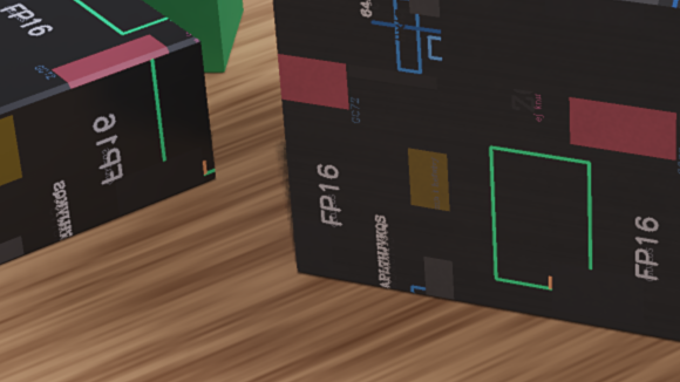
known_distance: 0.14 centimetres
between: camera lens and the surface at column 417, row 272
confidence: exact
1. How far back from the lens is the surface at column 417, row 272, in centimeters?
It looks closer to 37.4 centimetres, so I'd double-check that 0.14 centimetres.
